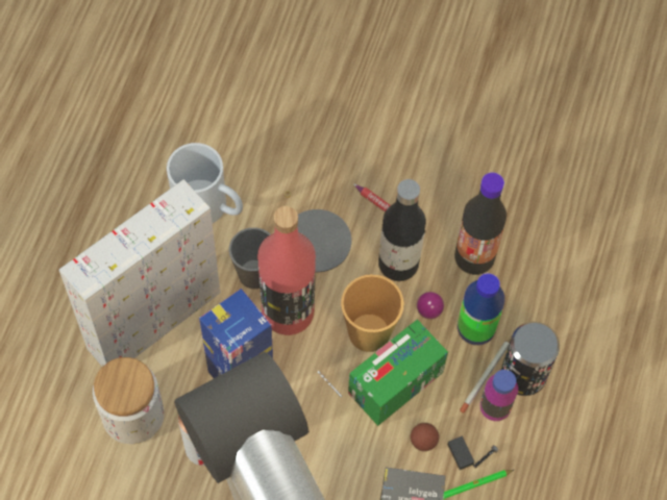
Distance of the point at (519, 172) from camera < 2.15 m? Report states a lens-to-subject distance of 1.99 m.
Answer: Yes.
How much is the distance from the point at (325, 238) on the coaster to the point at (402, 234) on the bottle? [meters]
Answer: About 0.17 m.
